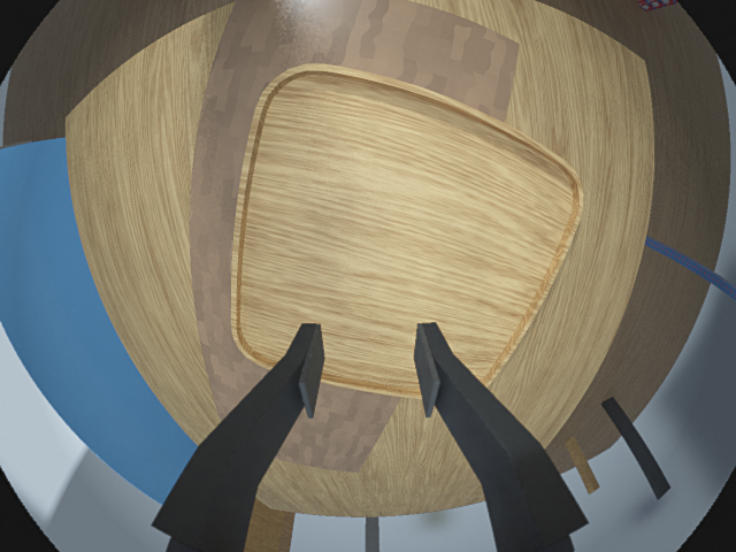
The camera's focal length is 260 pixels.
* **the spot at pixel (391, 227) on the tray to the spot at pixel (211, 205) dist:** 14.5cm.
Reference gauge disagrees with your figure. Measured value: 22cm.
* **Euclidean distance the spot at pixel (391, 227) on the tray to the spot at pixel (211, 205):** 22cm.
